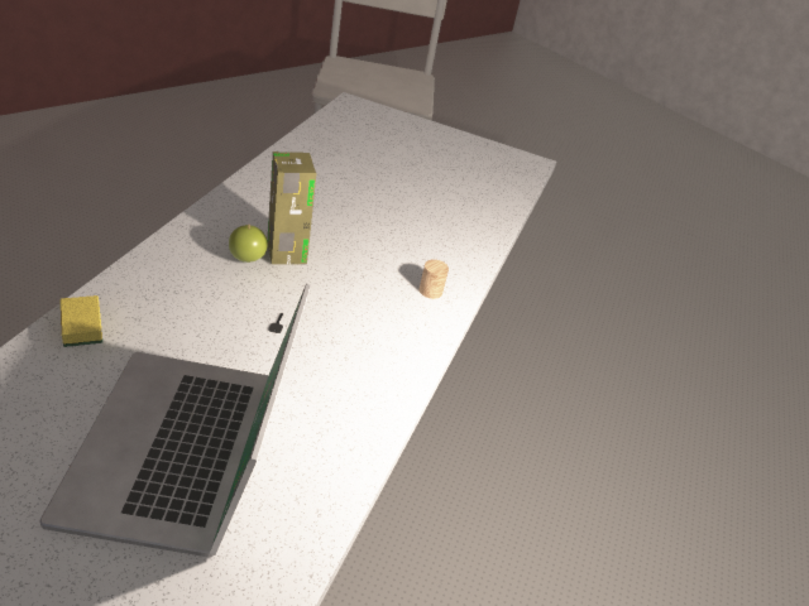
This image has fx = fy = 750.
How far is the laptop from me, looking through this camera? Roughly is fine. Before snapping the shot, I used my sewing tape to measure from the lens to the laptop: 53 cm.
53 cm
